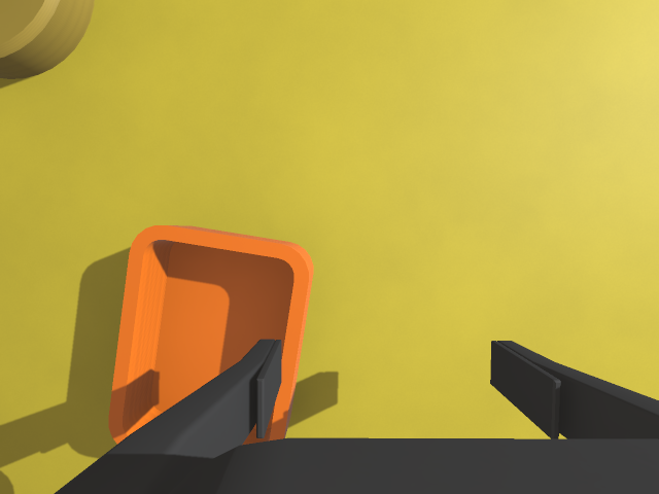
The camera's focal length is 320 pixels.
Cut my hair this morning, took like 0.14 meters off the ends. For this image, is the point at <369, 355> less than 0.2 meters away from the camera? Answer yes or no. Yes
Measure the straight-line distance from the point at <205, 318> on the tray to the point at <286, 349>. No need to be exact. Roughly 0.05 meters
